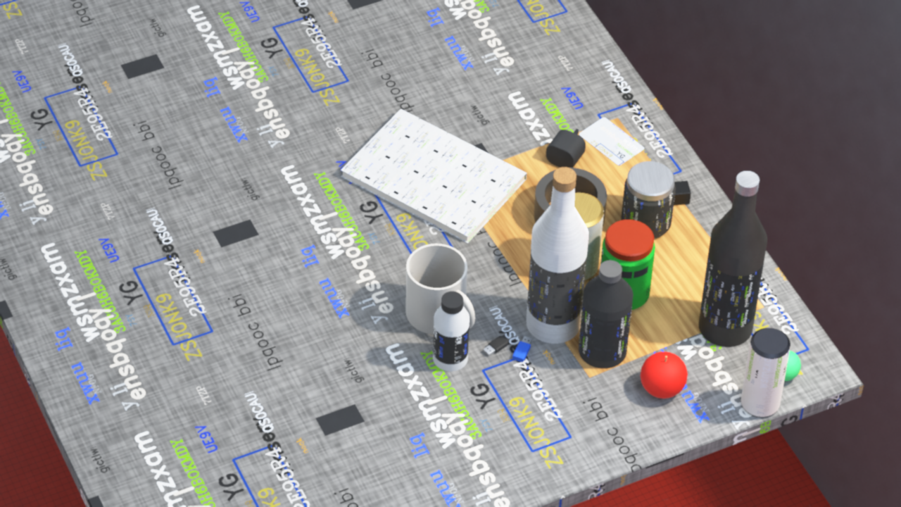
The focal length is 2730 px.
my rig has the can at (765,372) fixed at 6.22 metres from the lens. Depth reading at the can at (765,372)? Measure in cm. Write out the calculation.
Distance = 622.0 cm (your figure)
Answer: 622.0 cm
